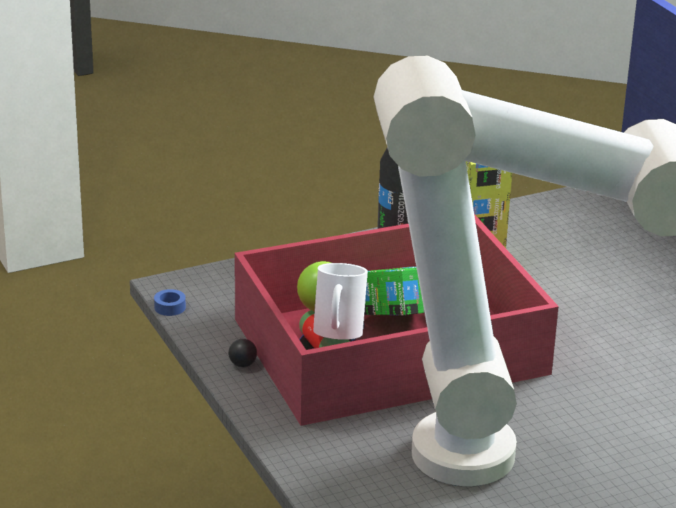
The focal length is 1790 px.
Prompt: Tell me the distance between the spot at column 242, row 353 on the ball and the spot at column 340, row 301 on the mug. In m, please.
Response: 0.18 m

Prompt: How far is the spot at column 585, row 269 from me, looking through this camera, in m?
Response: 2.95 m

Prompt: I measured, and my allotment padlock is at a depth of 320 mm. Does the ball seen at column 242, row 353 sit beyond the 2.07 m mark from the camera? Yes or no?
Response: yes

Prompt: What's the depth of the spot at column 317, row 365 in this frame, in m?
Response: 2.51 m

